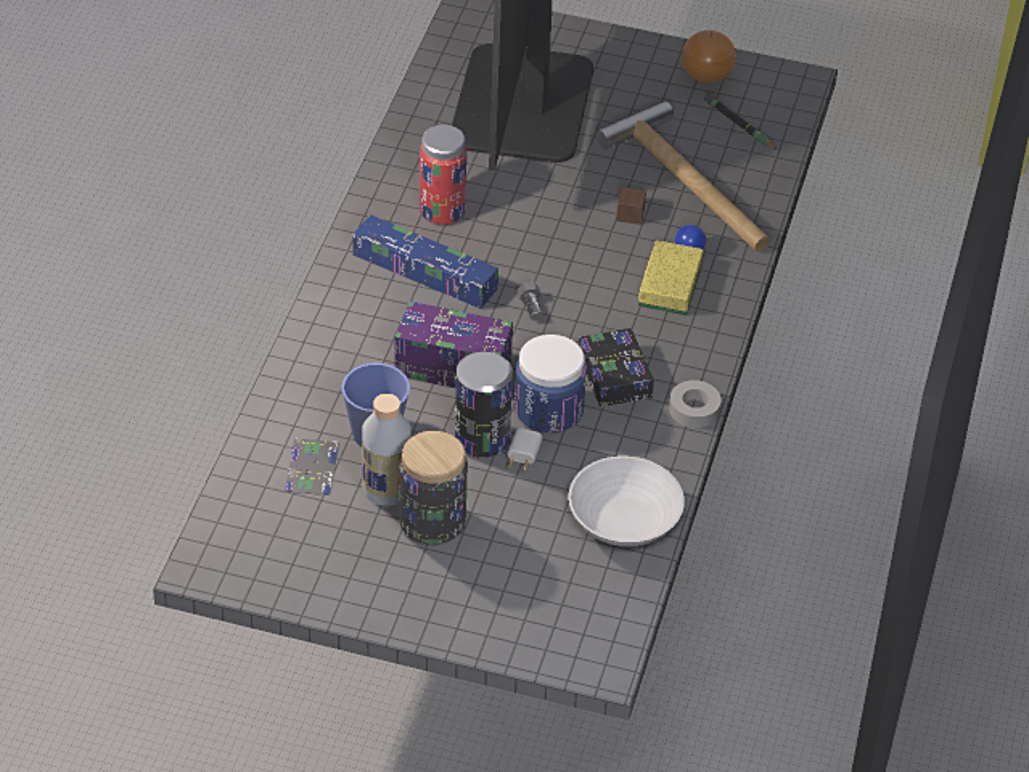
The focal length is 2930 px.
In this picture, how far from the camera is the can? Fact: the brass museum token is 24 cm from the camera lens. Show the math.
True size ≈ 6.4 cm
Edge pixels: (455, 404), (509, 406)
Size in the image = √((509 − 455)² + (406 − 404)²) = 54 px
Depth = focal length × true size ÷ size in the image = 2930 × 6.4 ÷ 54 = 347.3 cm
